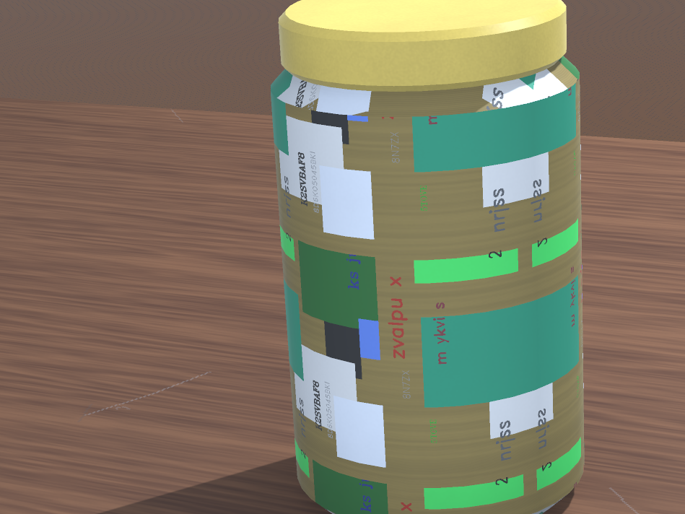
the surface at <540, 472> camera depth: 47 centimetres
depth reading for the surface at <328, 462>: 47.5 centimetres
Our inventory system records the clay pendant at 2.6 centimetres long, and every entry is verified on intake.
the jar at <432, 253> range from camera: 44.1 centimetres
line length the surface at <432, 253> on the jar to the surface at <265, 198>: 35.6 centimetres
